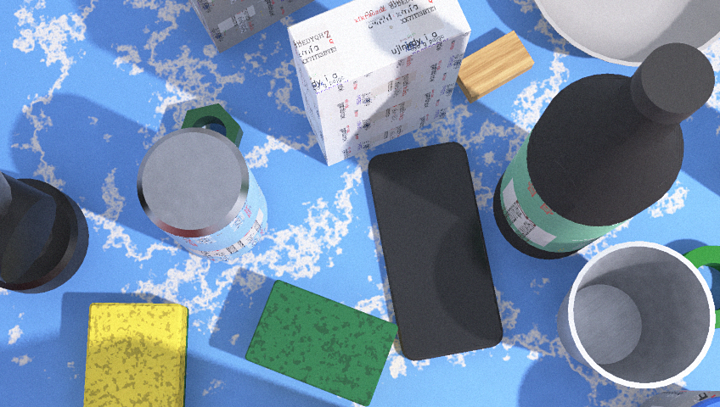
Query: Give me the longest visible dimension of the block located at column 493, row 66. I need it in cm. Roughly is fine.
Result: ~5 cm
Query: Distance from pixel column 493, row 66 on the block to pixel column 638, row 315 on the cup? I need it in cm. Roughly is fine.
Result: ~20 cm
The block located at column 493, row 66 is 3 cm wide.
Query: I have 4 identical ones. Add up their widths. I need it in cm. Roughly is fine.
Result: 12 cm
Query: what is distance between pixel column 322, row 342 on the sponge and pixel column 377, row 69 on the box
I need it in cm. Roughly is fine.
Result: ~21 cm
